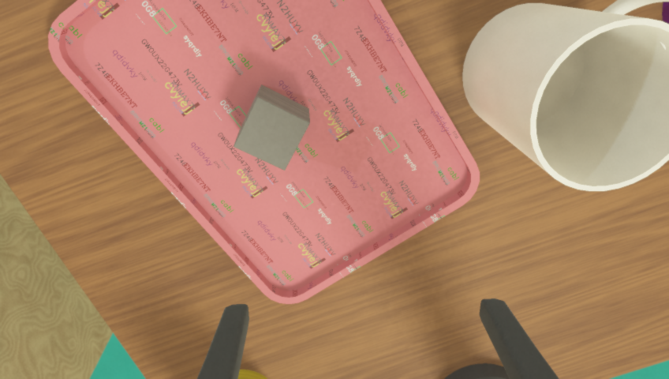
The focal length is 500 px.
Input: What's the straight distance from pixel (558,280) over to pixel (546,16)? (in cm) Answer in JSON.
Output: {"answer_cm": 24.7}
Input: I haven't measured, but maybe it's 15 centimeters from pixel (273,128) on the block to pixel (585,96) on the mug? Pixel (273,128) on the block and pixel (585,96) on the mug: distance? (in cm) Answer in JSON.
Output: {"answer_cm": 22}
